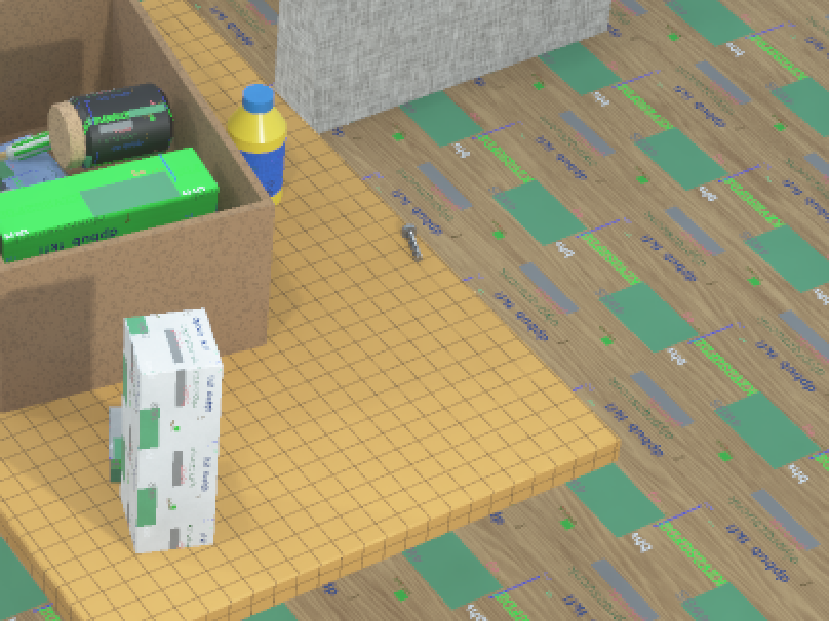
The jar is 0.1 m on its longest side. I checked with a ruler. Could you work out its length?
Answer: 0.1 m.
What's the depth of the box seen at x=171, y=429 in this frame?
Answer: 2.2 m.
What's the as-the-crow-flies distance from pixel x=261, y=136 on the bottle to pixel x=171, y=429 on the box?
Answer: 0.4 m.
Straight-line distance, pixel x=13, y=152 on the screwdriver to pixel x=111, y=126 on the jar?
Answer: 0.1 m.
